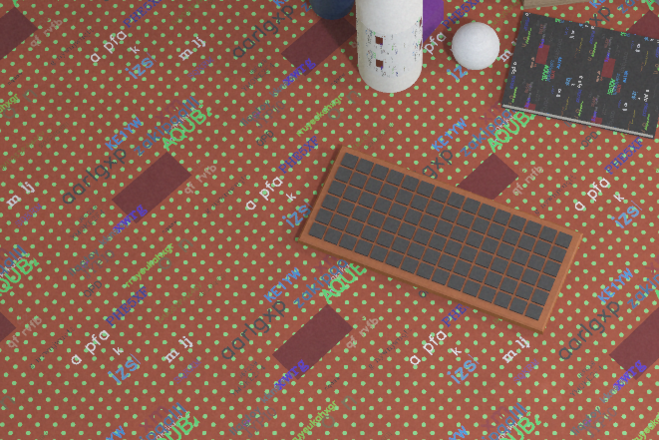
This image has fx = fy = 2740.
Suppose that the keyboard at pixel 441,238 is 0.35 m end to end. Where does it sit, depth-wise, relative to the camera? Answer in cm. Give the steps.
Physical size ~ 35.0 cm (as stated)
Endpoints: (319, 192), (562, 284)
Size in the image = sqrt((562 - 319)**2 + (284 - 192)**2) = 260 px
Depth = focal length * physical size / size in the image = 2740 * 35.0 / 260 = 368.8 cm
